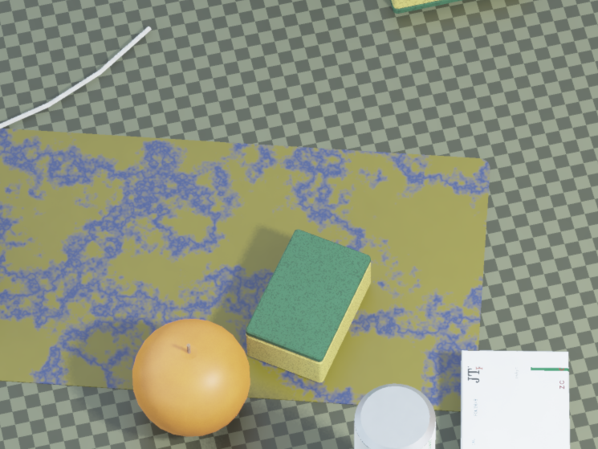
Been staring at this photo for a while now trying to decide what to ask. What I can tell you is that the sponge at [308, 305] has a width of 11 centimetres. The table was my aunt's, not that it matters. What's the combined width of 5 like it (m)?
0.55 meters
